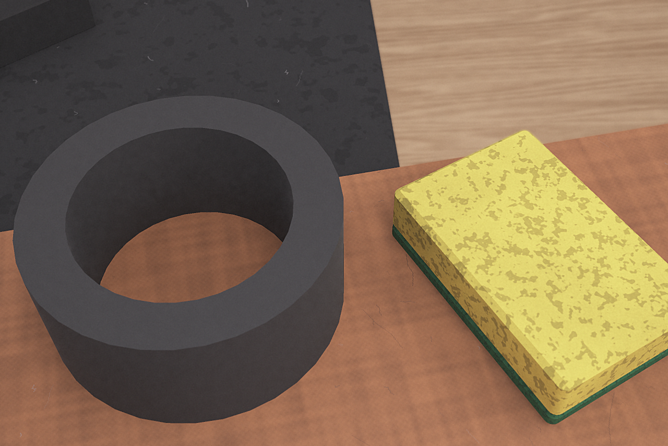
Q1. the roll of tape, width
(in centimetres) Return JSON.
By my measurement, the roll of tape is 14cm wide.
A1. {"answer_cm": 14}

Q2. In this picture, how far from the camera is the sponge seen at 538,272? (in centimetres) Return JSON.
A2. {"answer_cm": 39.5}

